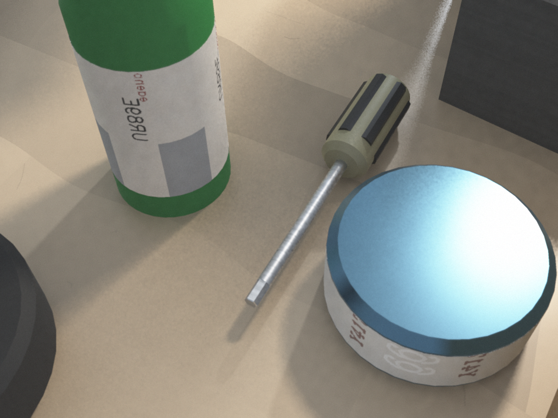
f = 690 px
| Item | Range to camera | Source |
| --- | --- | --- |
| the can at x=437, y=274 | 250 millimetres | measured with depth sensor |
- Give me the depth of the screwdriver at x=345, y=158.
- The depth is 307 millimetres.
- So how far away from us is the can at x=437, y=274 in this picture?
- The answer is 250 millimetres.
